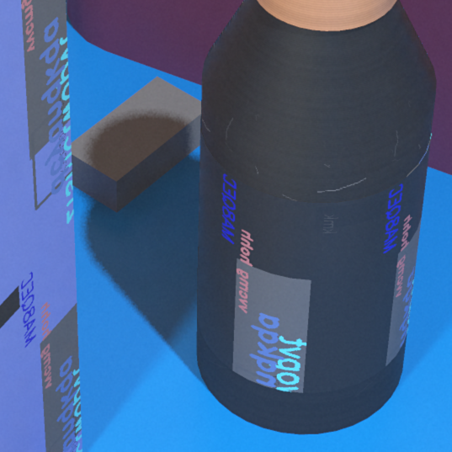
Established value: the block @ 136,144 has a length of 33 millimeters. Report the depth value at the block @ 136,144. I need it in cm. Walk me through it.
Physical span = 3.3 cm, as given
Edge pixels: (80, 188), (193, 97)
Span in the image = sqrt((193 - 80)^2 + (188 - 97)^2) = 145 px
Focal length ≈ 2200 px
Distance from the camera = focal length * physical span / span in the image = 2200 * 3.3 / 145 = 50.1 cm
